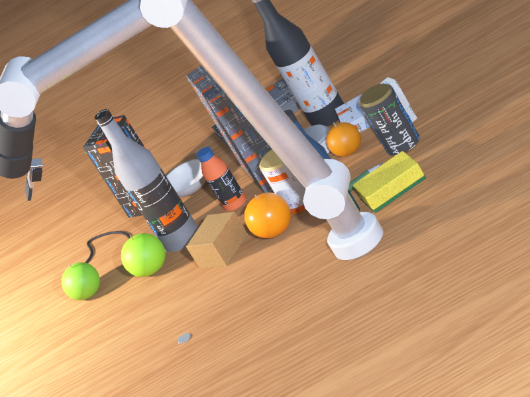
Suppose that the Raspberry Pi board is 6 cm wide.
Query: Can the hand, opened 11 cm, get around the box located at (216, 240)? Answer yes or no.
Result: yes
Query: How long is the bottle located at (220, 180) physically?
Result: 13 cm
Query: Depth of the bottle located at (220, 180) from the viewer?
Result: 426 cm
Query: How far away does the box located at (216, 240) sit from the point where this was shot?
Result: 412 cm
